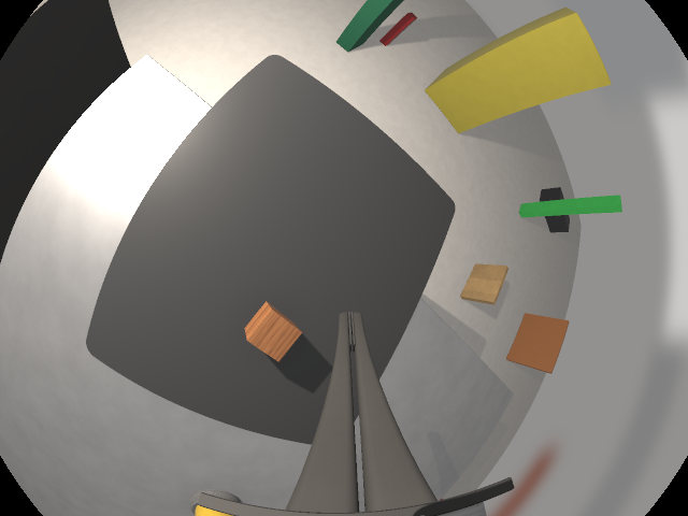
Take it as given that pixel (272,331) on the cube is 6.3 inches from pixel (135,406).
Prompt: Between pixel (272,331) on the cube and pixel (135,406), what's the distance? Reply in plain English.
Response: Taking depth into account, pixel (272,331) on the cube and pixel (135,406) are 6.3 inches apart.

